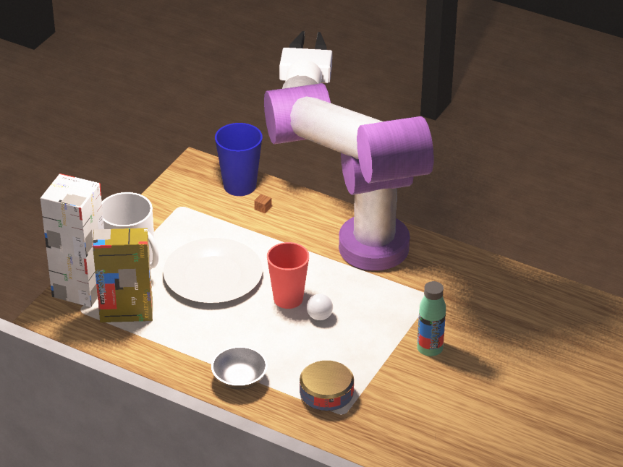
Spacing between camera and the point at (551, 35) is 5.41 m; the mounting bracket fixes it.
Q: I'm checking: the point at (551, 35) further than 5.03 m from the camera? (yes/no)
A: Yes
